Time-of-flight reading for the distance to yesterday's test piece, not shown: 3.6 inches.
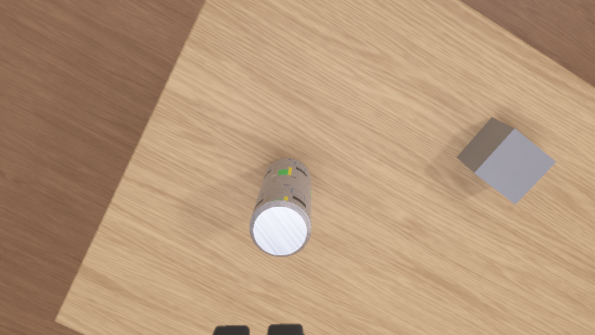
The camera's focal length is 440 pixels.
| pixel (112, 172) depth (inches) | 51.4 |
